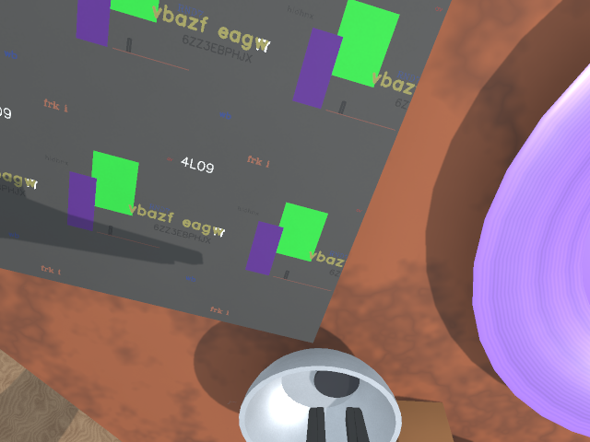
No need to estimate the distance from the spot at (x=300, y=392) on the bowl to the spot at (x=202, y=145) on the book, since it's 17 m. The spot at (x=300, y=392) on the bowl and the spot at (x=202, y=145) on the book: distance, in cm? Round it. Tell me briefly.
I think there's been a mix-up: it looks like 17 cm, not 17 m.
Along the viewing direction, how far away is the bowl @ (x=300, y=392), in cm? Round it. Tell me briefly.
Roughly 28 cm from the viewpoint.
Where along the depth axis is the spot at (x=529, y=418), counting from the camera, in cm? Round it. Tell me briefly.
It's 28 cm away.
